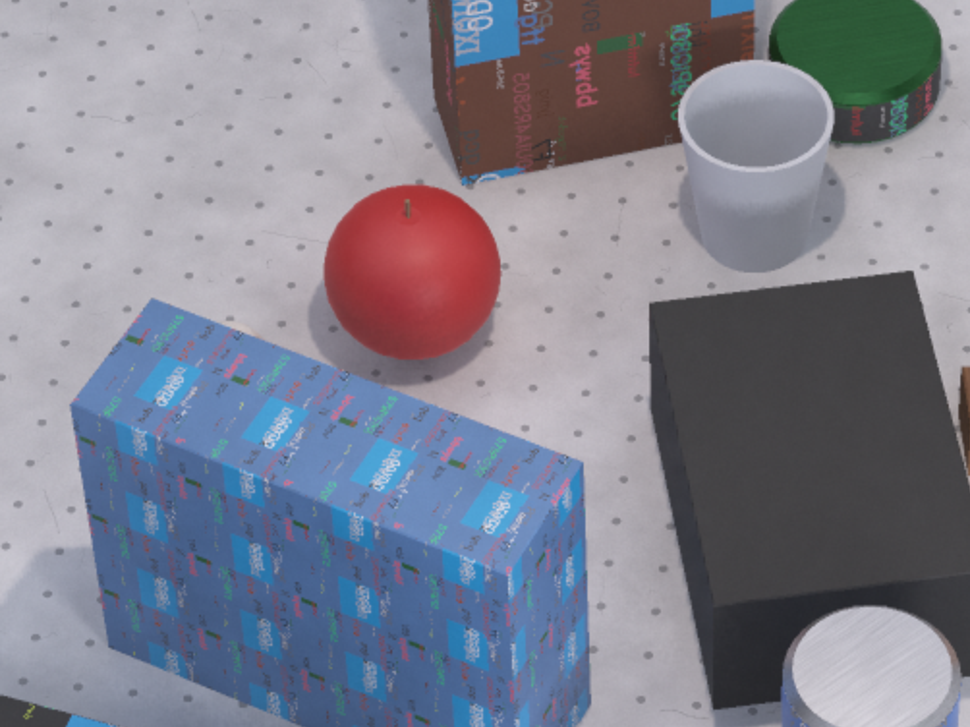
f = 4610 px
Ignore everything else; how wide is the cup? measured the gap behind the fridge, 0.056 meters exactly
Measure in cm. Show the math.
Depth: about 215.1 cm
Edge pixels: (688, 166), (822, 166)
Apparent size = 822 - 688 = 134 px
True size = depth * apparent size / focal length = 215.1 * 134 / 4610 = 6.3 cm
